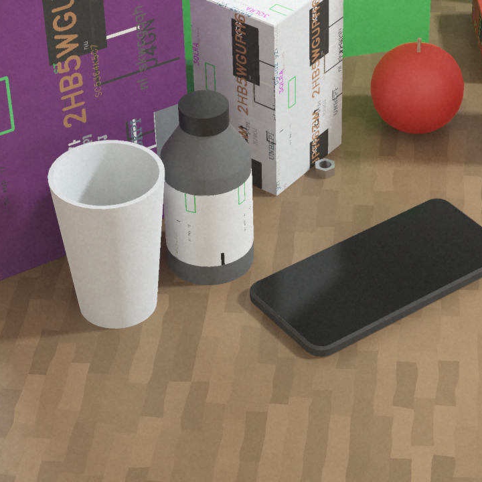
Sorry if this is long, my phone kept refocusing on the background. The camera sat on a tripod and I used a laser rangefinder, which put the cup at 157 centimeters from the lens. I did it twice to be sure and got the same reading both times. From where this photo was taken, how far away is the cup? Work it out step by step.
Depth ~ 157.0 cm (given)
No estimate is needed, so the answer is 157.0 cm.
